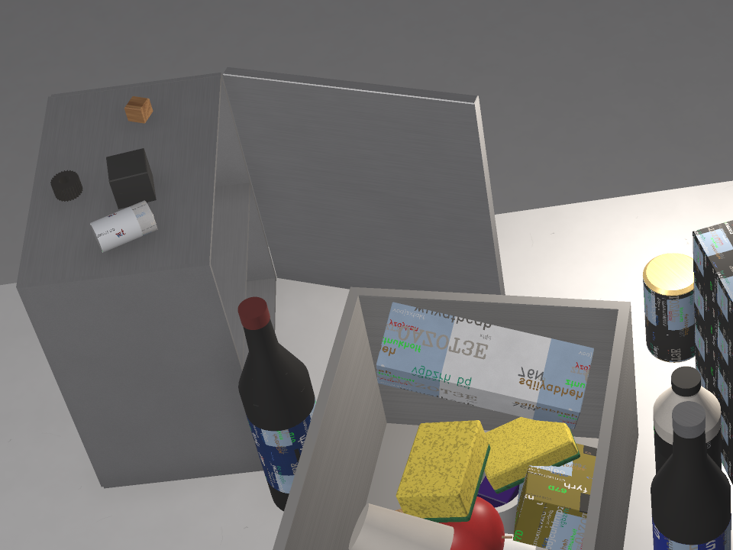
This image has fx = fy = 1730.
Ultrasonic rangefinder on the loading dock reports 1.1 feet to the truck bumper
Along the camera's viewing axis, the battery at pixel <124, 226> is 5.8 feet out.
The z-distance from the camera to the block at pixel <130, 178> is 5.9 feet.
